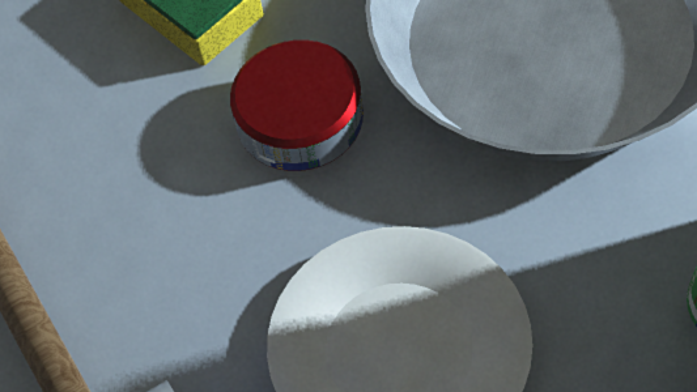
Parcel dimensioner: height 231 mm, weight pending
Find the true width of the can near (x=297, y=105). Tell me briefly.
The can near (x=297, y=105) measures 83 mm across.
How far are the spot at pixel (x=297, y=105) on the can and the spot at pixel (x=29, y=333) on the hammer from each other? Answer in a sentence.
The direct distance between the spot at pixel (x=297, y=105) on the can and the spot at pixel (x=29, y=333) on the hammer works out to 222 mm.
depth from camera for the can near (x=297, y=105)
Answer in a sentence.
Measured from the camera, the can near (x=297, y=105) is 783 mm away.
